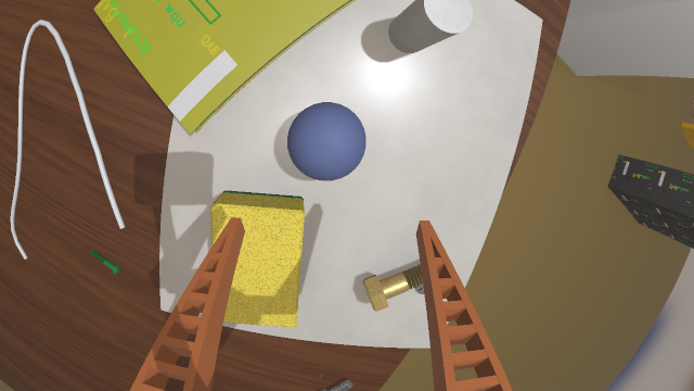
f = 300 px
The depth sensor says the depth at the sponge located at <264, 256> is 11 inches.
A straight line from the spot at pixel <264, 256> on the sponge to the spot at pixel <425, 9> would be 10 inches long.
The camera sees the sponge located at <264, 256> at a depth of 11 inches.
